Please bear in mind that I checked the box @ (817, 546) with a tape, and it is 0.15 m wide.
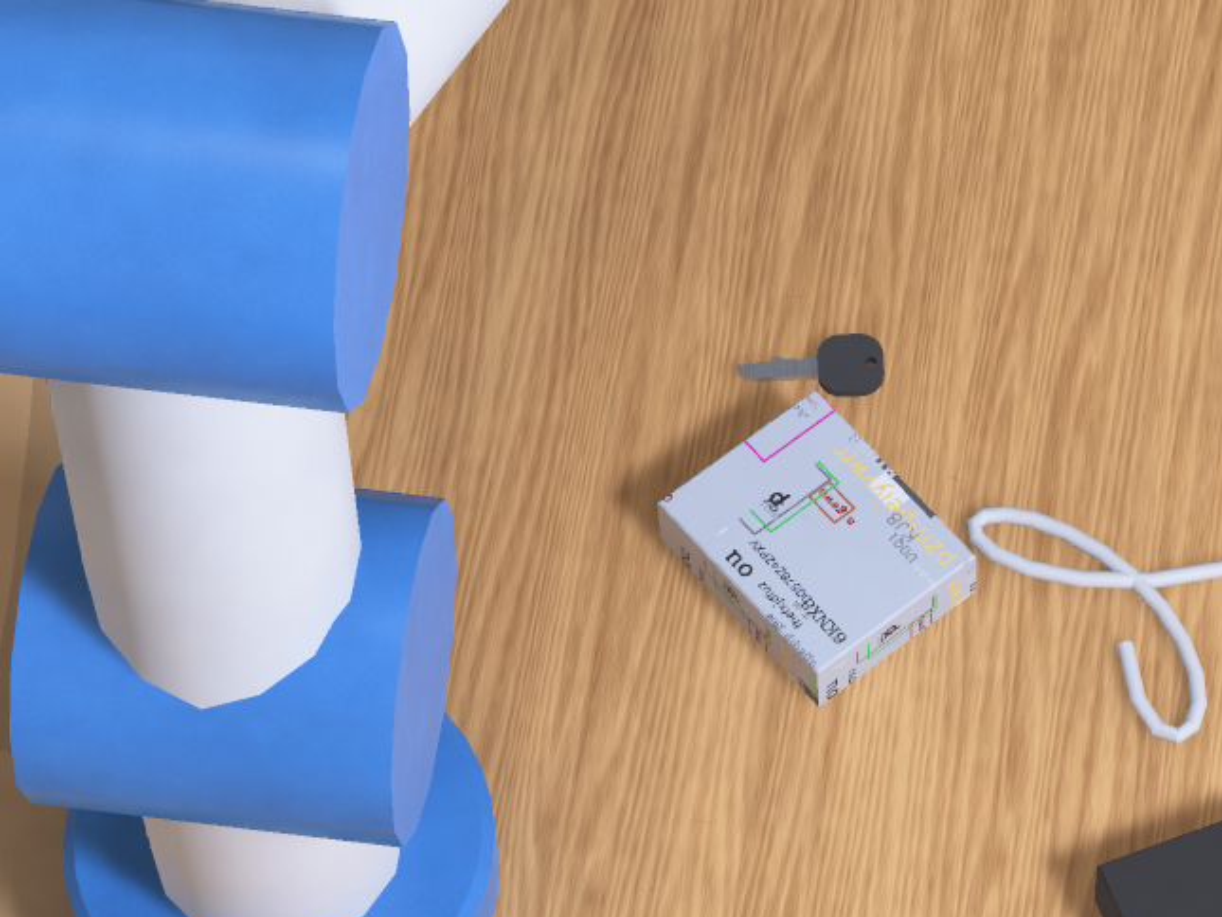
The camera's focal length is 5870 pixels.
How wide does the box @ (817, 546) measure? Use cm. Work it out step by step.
True span ≈ 15.0 cm (as stated)
No estimate is needed, so the answer is 15.0 cm.
